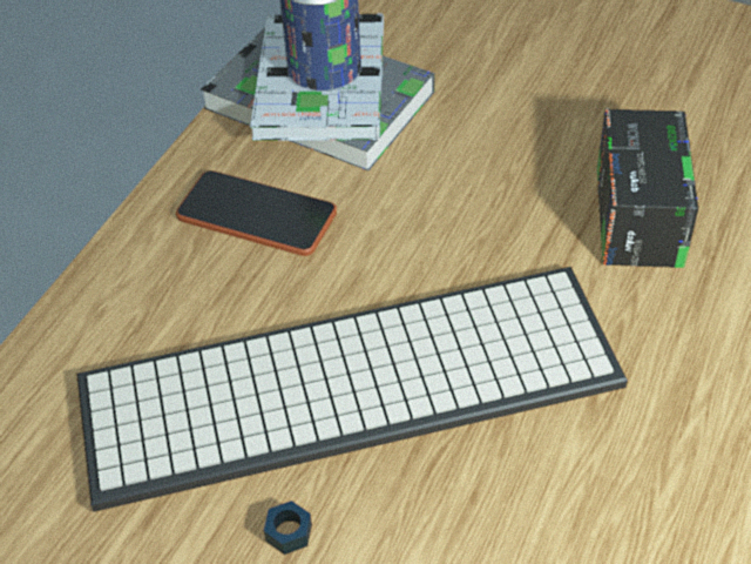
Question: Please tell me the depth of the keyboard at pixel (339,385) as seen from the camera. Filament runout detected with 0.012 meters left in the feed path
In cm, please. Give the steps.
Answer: Physical span ≈ 43.2 cm
Endpoints: (84, 442), (599, 323)
Span in pixels = sqrt((599 - 84)^2 + (442 - 323)^2) = 529 px
Focal length ≈ 1190 px
Distance = focal length * physical span / span in pixels = 1190 * 43.2 / 529 = 97.2 cm
